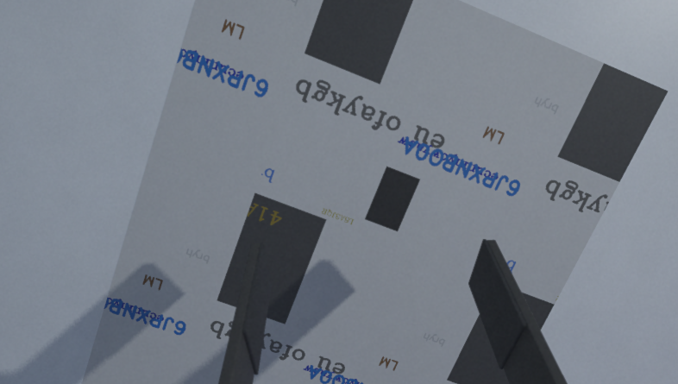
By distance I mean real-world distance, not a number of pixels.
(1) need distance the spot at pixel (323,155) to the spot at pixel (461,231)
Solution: 7.6 centimetres.
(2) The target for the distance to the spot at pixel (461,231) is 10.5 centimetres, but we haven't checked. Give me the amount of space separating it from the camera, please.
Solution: 17.7 centimetres.
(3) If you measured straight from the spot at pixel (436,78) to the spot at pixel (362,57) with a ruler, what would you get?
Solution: 3.4 centimetres.
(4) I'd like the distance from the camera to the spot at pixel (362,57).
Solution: 16.1 centimetres.
